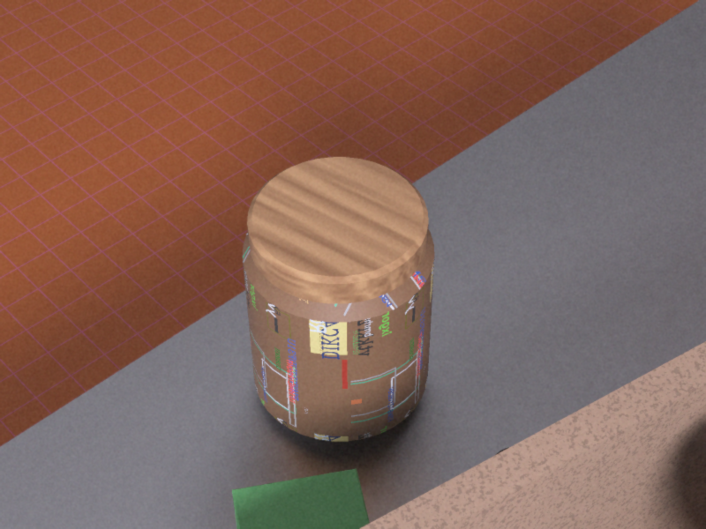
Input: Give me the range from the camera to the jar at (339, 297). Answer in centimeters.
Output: It's about 49.3 cm away.
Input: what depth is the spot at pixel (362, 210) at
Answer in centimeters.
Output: Around 51.2 cm.
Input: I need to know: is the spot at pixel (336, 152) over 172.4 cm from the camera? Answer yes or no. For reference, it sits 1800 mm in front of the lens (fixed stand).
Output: Yes.
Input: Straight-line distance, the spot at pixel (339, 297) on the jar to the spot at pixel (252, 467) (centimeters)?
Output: I get 11 cm.
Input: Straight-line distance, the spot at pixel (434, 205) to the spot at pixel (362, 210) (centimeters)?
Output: It comes to 16.8 cm.
